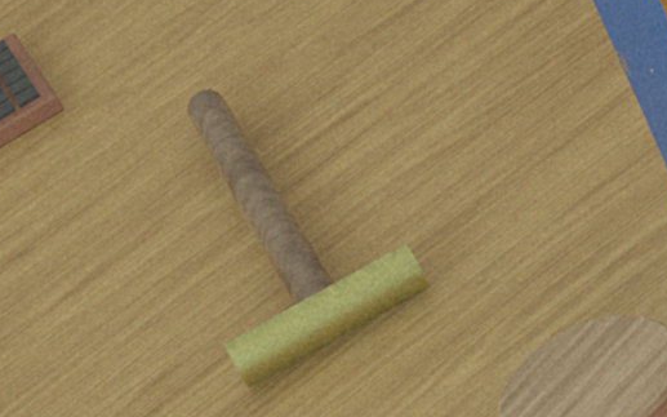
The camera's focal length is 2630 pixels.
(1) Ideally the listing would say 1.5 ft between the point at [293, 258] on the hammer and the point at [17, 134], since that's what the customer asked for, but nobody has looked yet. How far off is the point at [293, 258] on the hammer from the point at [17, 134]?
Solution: 1.3 ft
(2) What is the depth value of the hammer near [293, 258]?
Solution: 4.7 ft
